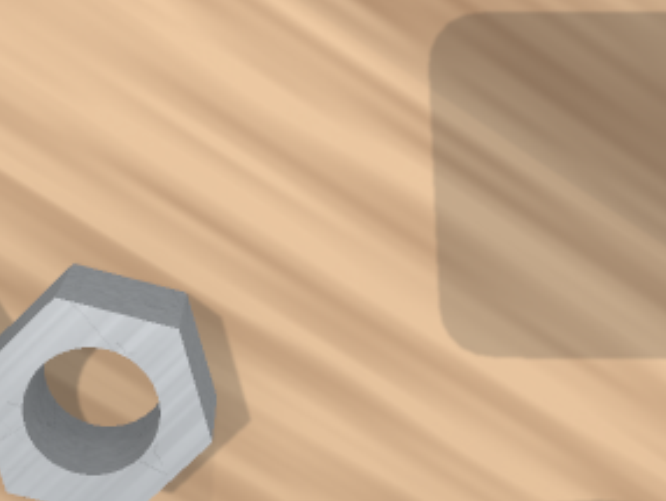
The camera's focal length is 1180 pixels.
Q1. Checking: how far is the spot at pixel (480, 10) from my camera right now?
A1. 14.2 centimeters

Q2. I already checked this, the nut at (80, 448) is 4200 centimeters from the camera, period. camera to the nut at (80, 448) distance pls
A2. About 14.8 centimeters, going by the photo. Is 4200 centimeters a typo?

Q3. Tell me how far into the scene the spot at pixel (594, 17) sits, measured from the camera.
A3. 14.3 centimeters

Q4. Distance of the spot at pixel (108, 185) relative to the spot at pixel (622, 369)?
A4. 7.1 centimeters

